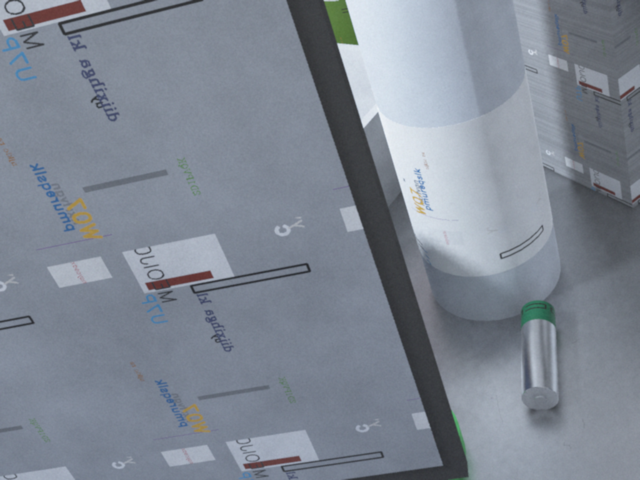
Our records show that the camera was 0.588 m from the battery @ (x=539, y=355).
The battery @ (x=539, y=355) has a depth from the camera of 0.588 m.
